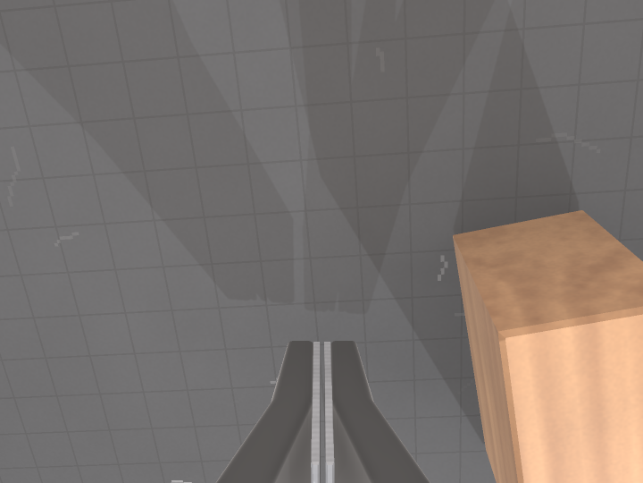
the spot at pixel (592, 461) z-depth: 0.09 meters
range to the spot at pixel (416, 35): 0.11 meters
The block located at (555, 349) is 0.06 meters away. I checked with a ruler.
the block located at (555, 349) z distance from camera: 0.06 meters
